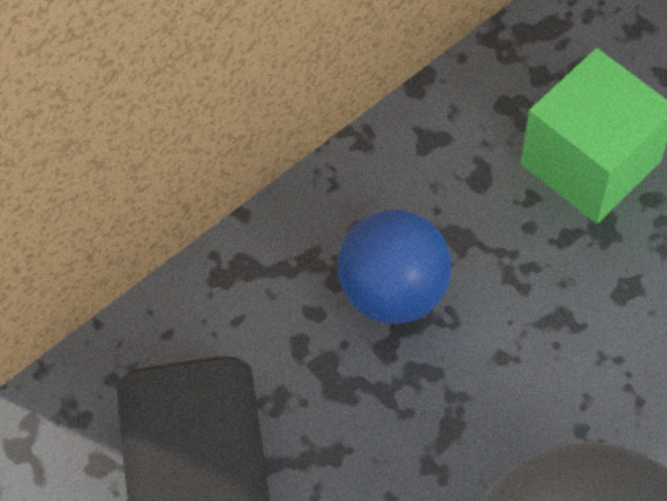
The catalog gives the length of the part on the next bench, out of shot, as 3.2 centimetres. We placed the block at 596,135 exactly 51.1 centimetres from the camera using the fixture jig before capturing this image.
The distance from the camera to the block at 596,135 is 51.1 centimetres.
